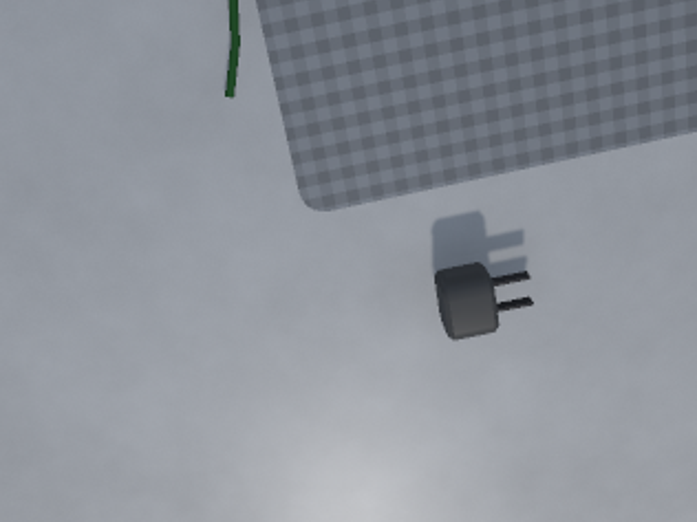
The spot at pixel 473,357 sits 0.443 m from the camera.
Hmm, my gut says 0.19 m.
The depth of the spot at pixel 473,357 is 0.443 m.
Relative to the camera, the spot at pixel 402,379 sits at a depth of 0.444 m.
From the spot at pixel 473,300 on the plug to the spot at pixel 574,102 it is 0.093 m.
